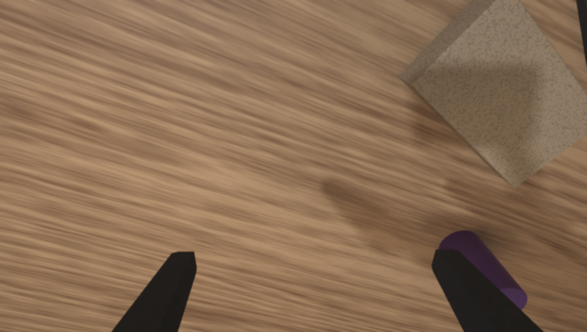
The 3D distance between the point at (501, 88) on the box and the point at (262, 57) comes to 0.15 m.
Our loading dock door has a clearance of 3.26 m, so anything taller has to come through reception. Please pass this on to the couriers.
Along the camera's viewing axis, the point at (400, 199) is 0.26 m out.
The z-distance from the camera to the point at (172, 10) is 0.19 m.
